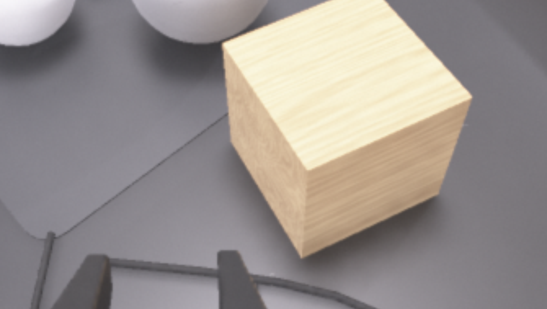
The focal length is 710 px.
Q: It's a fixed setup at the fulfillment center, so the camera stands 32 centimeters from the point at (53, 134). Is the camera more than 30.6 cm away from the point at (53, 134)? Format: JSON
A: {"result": true}
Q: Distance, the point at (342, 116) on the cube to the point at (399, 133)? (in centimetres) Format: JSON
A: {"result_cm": 2}
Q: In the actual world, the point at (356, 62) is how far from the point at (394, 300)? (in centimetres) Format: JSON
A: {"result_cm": 9.1}
